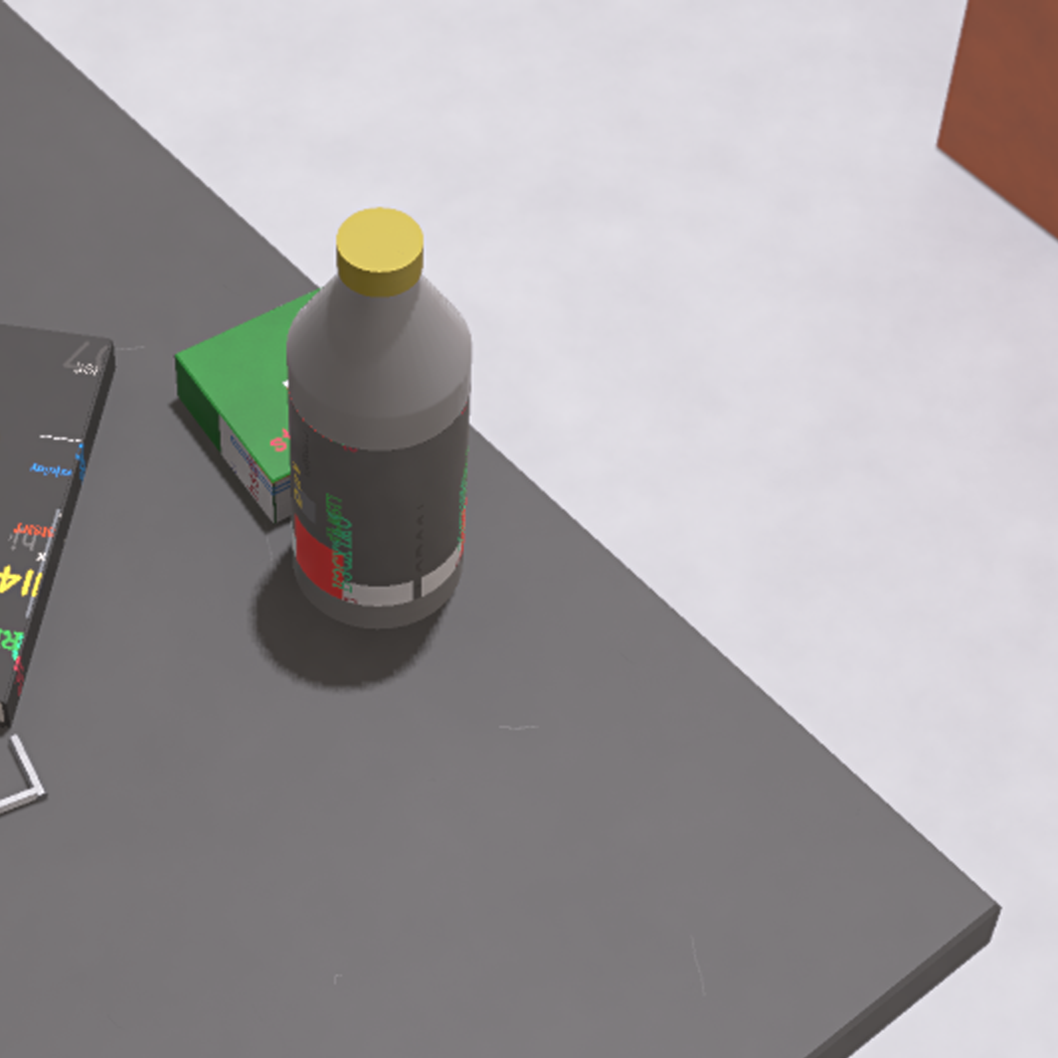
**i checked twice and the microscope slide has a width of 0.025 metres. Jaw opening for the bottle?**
Approx. 0.064 metres

